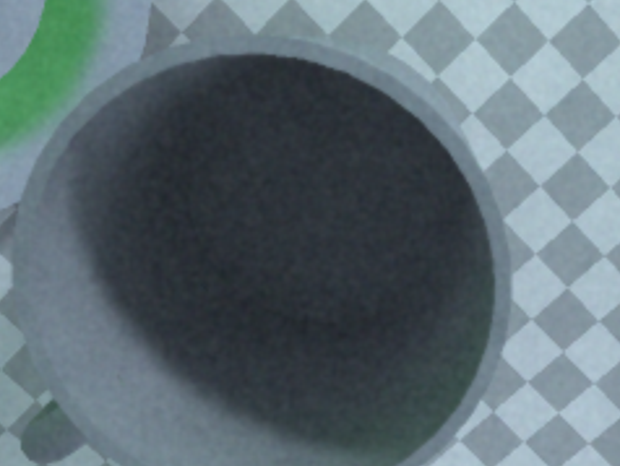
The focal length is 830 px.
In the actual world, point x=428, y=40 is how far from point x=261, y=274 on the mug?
About 3.4 inches.

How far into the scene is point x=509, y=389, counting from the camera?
10.2 inches.

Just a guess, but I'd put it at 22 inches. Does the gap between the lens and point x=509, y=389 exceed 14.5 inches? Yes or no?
No.

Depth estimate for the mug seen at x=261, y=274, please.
I'd estimate 10.1 inches.

